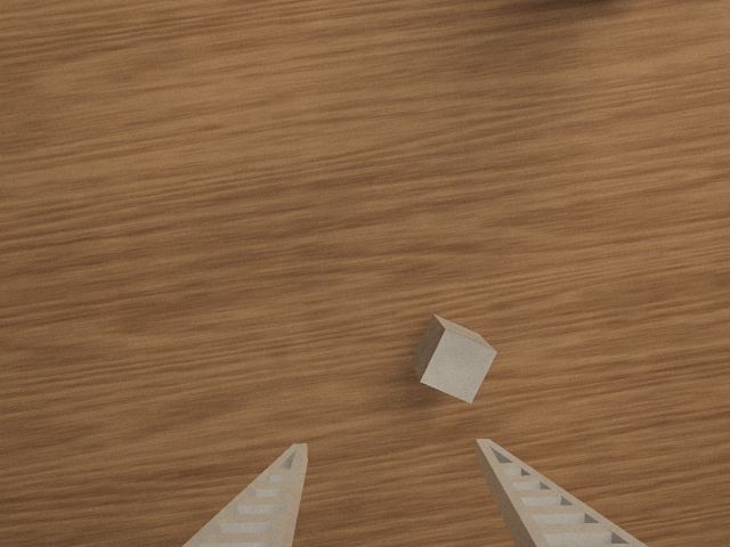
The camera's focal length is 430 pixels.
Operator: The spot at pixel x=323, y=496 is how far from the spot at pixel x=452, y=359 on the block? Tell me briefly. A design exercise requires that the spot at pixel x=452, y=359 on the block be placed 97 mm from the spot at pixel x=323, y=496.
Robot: Around 129 mm, point to point.
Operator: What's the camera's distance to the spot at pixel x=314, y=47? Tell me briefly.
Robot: It's roughly 236 mm from the lens.
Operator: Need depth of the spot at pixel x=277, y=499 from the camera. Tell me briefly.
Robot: Somewhere near 125 mm.
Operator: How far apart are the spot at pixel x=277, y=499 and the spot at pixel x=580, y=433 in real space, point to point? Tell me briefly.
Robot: The distance is about 222 mm.
